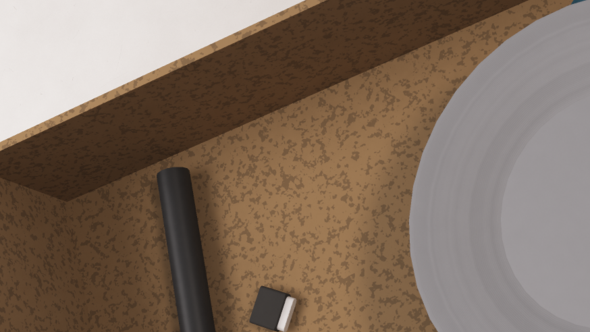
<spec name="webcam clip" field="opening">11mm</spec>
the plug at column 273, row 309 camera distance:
849mm
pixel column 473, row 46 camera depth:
843mm
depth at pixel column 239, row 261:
881mm
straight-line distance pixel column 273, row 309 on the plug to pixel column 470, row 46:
231mm
